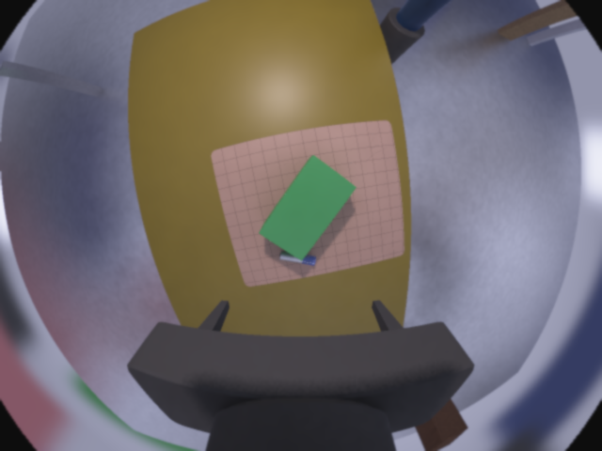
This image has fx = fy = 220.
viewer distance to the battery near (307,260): 0.389m
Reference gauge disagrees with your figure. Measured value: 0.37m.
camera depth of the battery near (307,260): 0.37m
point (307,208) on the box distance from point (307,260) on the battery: 0.11m
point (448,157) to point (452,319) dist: 1.303m
